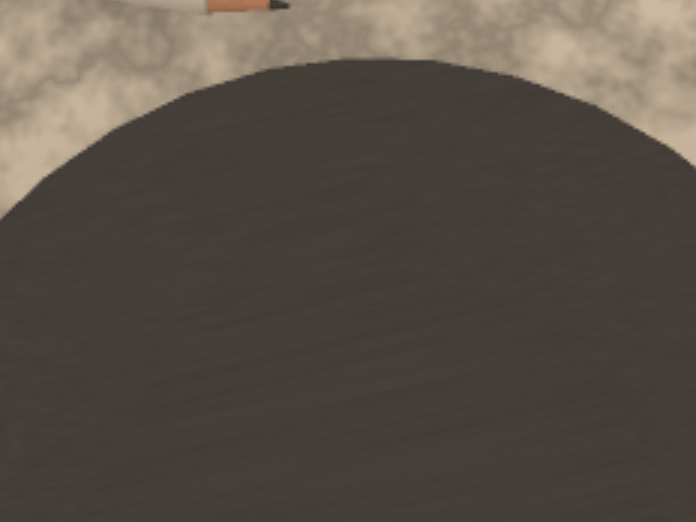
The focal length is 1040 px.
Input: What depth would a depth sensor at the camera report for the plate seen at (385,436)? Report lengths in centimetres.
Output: Approximately 22.4 centimeters
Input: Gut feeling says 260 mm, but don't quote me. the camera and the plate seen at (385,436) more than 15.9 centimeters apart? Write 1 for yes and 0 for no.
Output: 1
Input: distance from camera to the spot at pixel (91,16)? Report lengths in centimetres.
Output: Approximately 25.3 centimeters
